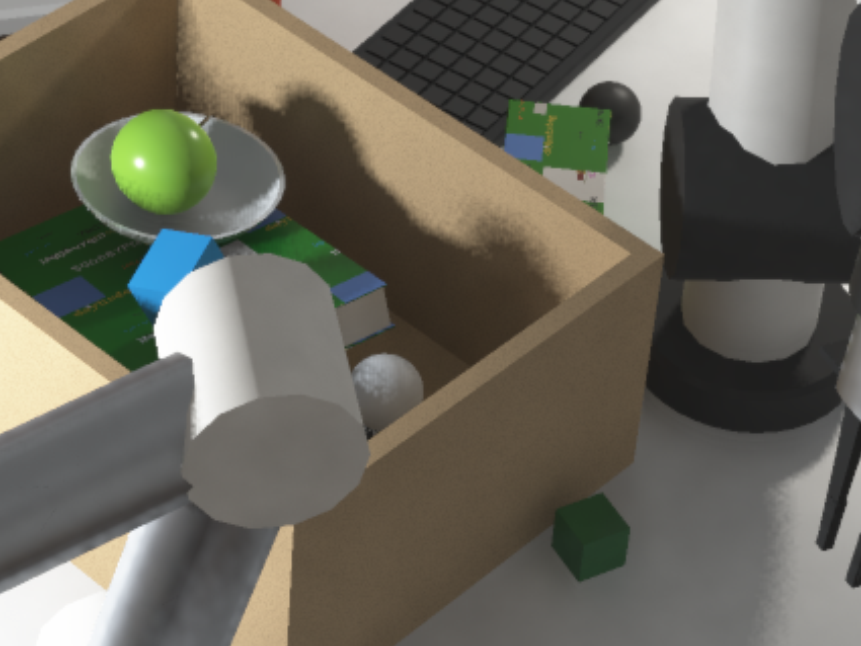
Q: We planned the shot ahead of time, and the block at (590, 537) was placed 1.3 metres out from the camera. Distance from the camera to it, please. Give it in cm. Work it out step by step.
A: Depth ≈ 130.0 cm (given)
Answer: 130.0 cm
